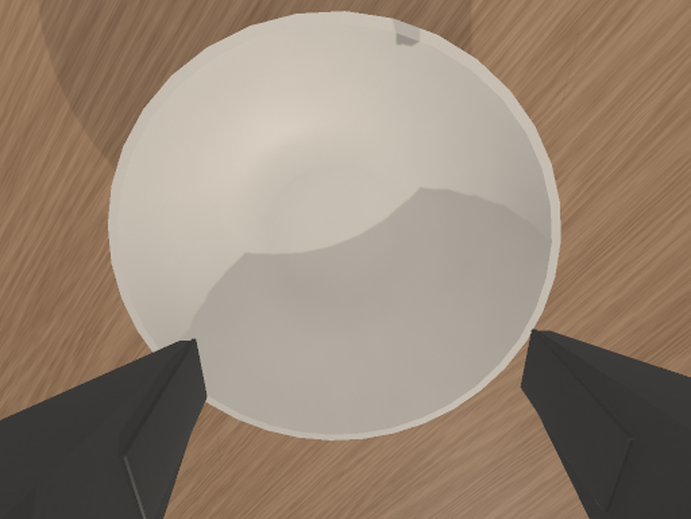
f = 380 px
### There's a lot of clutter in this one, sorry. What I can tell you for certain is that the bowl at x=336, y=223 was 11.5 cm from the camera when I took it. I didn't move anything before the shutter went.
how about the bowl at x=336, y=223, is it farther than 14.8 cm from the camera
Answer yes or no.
no

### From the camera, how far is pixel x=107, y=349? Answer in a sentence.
It's 13.3 cm away.

